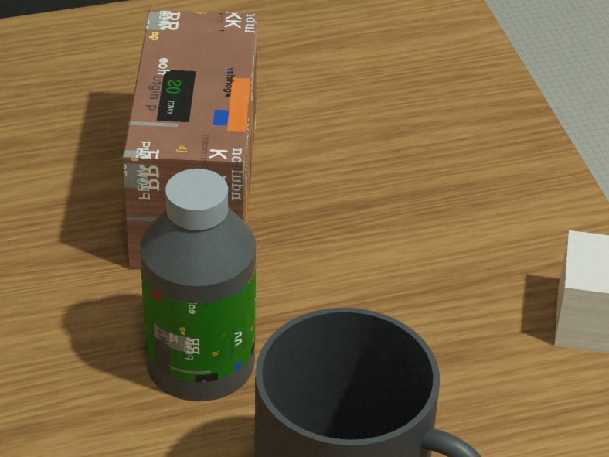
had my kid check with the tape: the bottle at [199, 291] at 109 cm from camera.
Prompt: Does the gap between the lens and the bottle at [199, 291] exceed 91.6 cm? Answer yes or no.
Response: Yes.

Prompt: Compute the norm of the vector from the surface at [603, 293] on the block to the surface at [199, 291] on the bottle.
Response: 28.5 cm.

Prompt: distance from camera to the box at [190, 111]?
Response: 121.8 cm.

